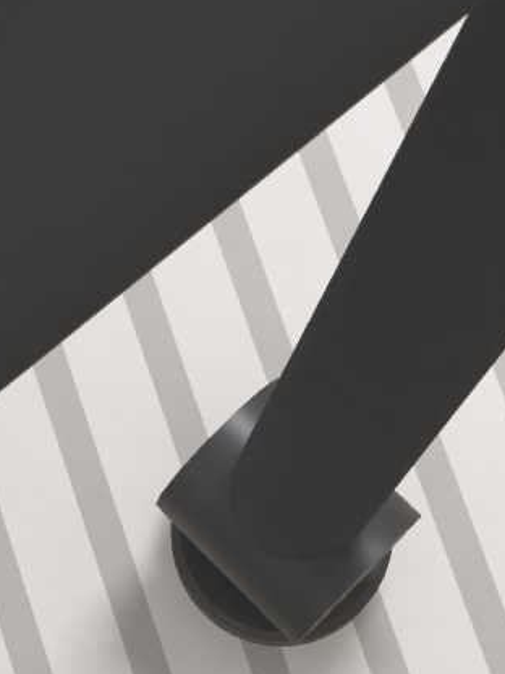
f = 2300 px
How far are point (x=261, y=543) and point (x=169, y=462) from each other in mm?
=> I'd say 148 mm.
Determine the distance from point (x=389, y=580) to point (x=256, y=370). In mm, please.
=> 114 mm
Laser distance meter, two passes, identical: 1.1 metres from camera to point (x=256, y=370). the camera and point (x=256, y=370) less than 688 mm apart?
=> Nope
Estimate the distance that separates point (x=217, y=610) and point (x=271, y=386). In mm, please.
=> It comes to 123 mm.
